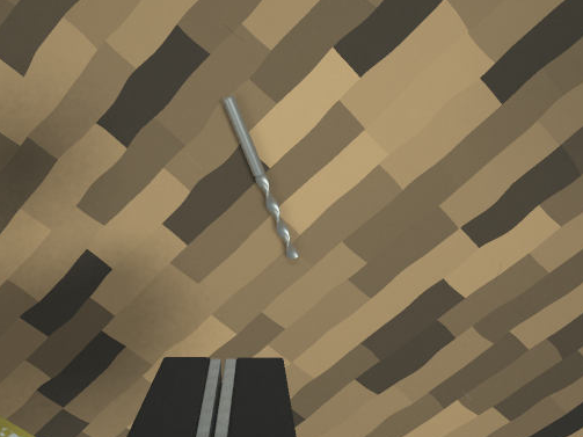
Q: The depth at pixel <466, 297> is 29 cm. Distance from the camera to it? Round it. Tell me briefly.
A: 29 cm.
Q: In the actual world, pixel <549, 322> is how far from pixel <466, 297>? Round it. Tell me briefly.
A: It comes to 5 cm.
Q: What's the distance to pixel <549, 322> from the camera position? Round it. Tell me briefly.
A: The camera is 30 cm from pixel <549, 322>.
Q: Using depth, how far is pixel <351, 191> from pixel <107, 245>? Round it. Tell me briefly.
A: It comes to 12 cm.
